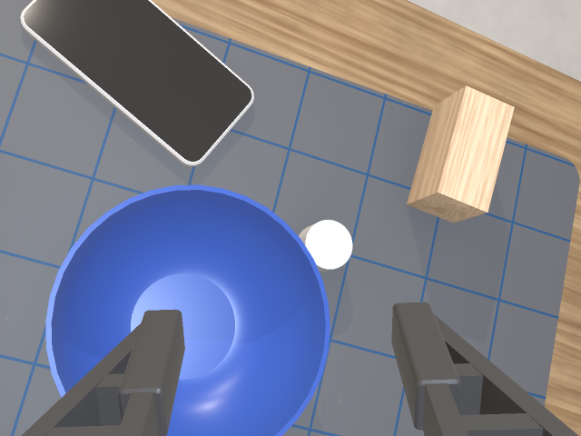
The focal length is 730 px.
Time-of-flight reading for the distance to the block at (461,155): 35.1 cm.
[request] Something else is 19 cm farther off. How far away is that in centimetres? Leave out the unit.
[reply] 54.1
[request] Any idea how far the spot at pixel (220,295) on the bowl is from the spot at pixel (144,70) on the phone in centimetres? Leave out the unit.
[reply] 11.1
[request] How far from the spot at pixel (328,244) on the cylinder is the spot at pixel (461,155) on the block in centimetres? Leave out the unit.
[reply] 7.8
